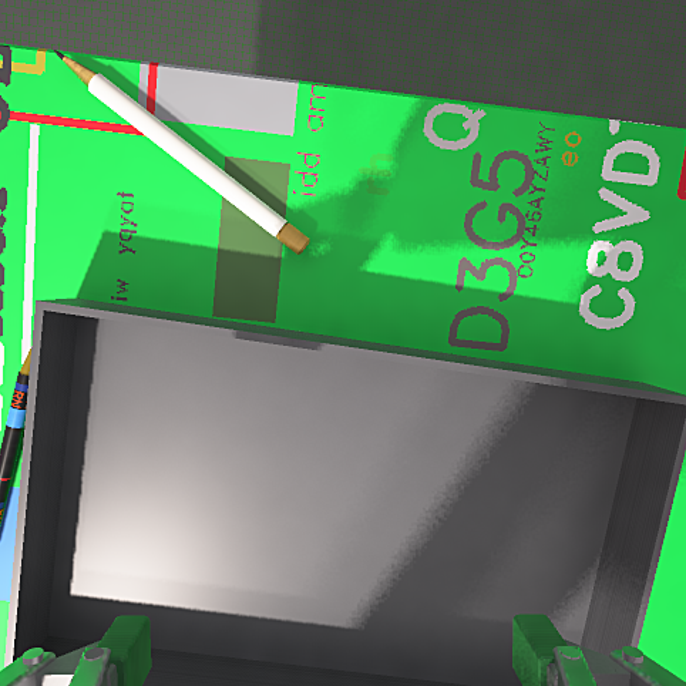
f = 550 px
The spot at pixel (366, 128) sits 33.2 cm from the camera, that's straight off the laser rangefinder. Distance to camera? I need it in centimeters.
33.2 centimeters
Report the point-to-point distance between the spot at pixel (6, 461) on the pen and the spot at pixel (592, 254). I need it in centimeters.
38.4 centimeters
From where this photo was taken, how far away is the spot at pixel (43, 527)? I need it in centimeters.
31.8 centimeters
